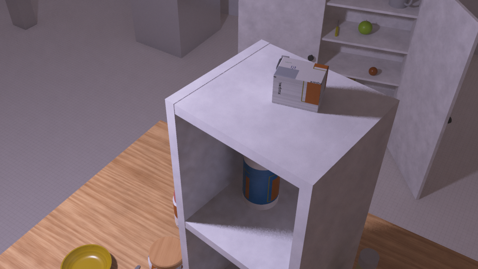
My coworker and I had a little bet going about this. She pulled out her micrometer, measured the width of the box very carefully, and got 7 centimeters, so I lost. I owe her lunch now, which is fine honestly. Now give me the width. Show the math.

True size = 7.0 cm (from the question)
Answer: 7.0 cm
